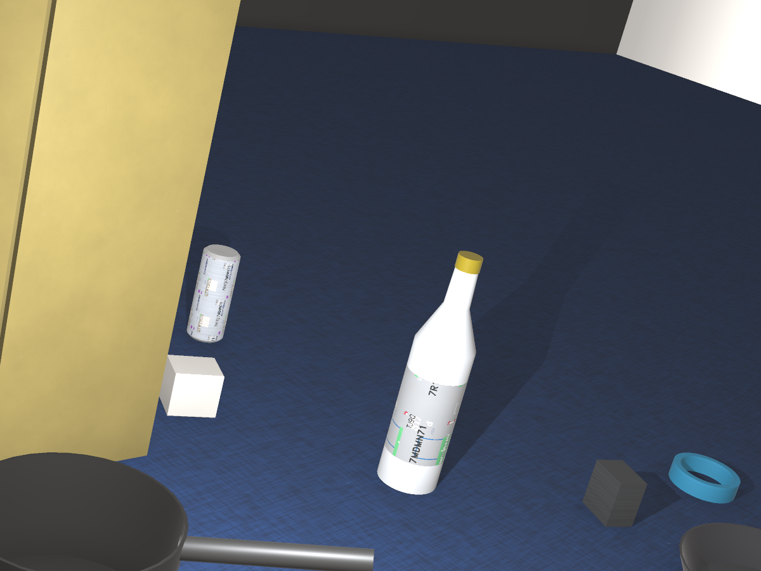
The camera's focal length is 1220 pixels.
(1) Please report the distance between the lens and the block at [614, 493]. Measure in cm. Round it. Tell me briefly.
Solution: Along the camera's viewing axis, the block at [614, 493] is 152 cm out.
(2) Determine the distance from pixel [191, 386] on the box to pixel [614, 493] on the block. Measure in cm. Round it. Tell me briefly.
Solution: From pixel [191, 386] on the box to pixel [614, 493] on the block it is 54 cm.
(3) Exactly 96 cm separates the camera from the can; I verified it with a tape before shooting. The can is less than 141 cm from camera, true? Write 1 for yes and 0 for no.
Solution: 1
